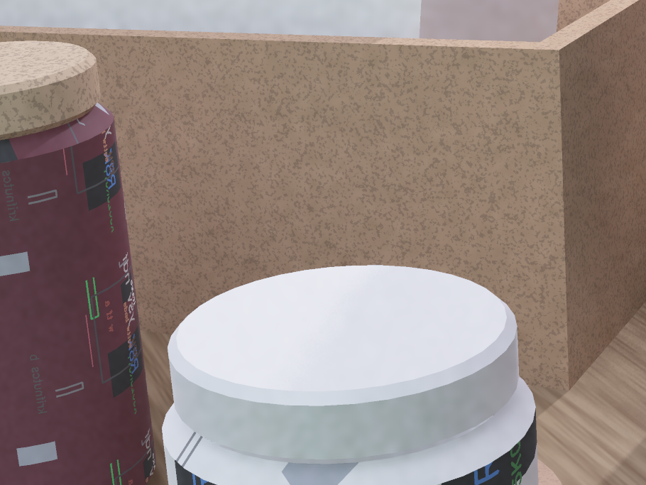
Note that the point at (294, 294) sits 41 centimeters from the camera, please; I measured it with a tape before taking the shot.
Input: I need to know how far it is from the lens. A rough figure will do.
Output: 41 centimeters
